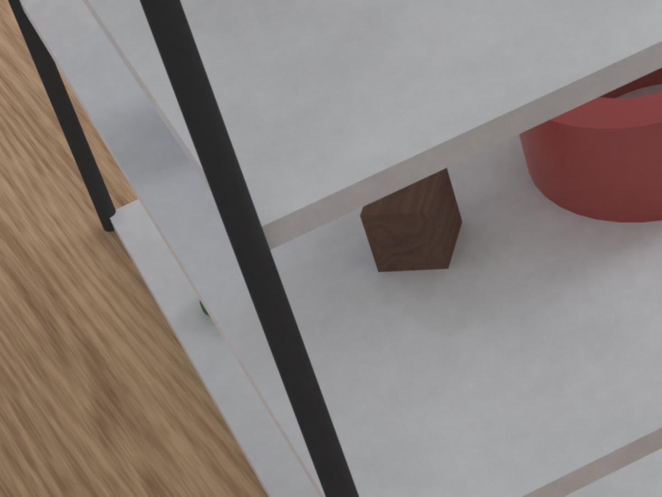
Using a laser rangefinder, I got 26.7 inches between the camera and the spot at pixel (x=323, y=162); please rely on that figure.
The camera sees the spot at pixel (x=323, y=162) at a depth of 26.7 inches.
